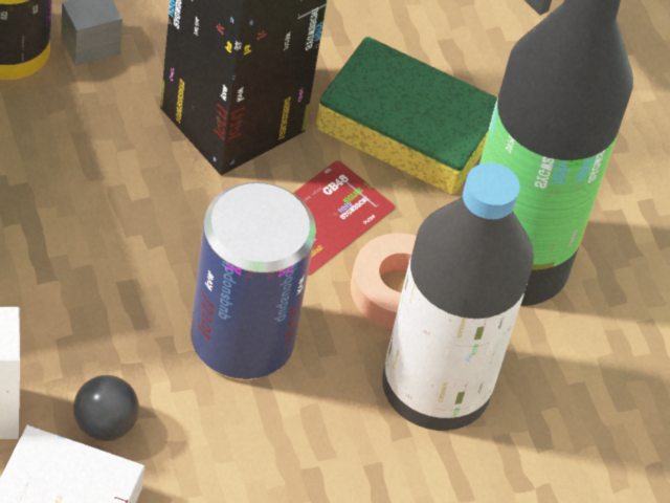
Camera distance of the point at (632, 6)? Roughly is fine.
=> About 5 ft
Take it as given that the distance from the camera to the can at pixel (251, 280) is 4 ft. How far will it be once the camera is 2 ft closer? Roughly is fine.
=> 2 ft
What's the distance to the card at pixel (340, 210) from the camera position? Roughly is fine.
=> About 5 ft
